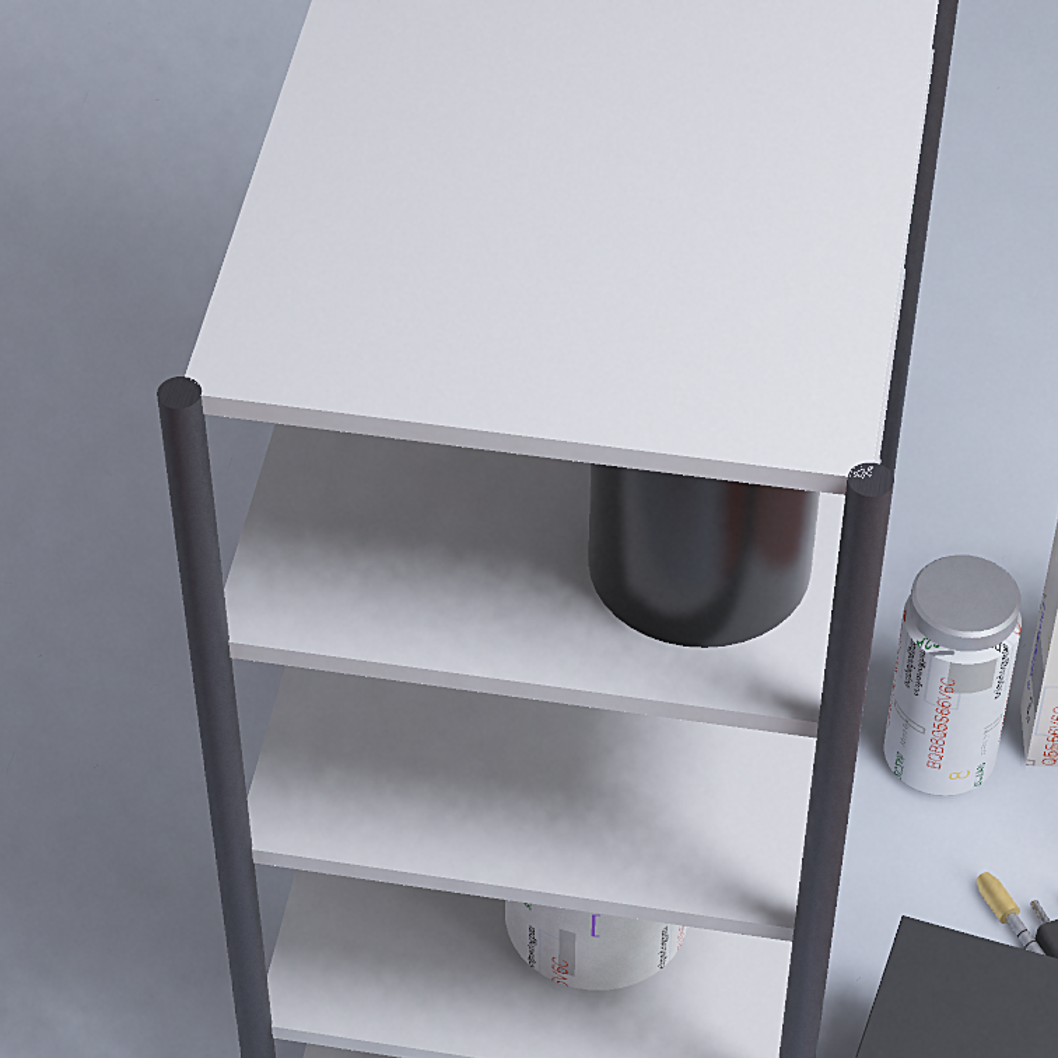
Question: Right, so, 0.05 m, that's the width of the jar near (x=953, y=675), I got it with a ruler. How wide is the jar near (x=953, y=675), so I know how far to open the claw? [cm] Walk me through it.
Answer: True span = 5.0 cm (as stated)
Answer: 5.0 cm
